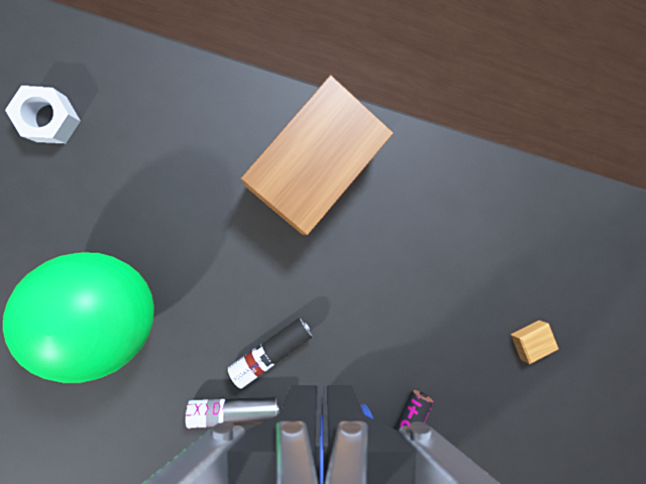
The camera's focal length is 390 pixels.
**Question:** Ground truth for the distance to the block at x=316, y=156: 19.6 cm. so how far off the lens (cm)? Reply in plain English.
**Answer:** Based on your figure, 19.6 cm.

